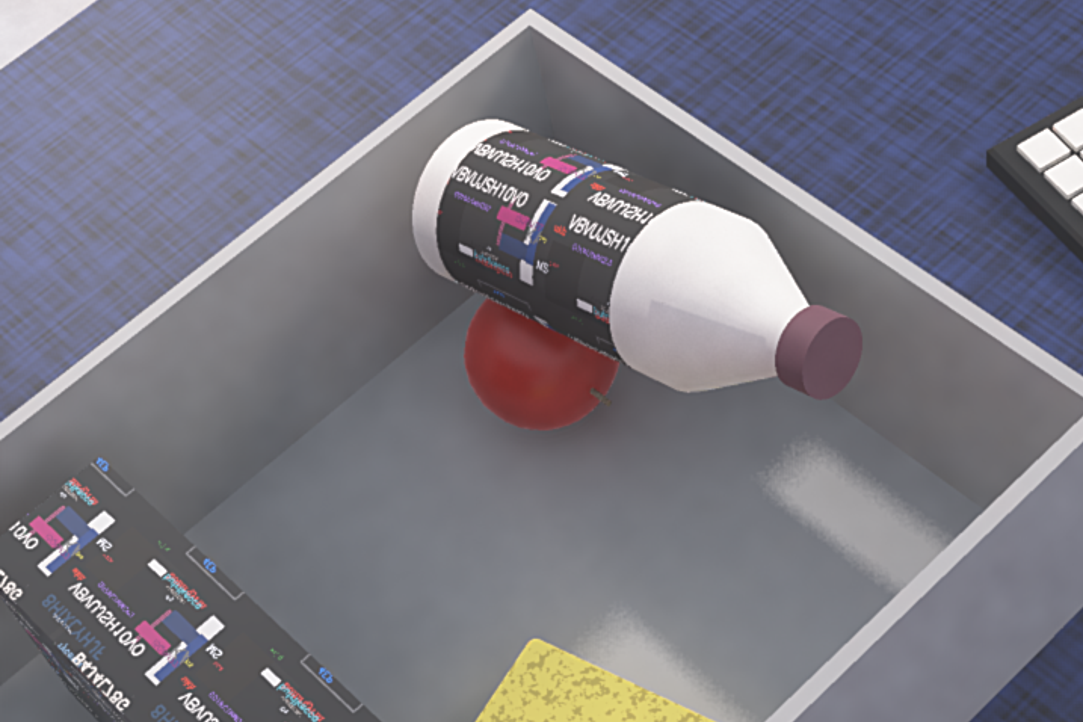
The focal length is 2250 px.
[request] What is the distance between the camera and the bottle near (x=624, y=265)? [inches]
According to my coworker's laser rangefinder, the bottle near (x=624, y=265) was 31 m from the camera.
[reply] About 31.2 inches, going by the photo. Is 31 m a typo?
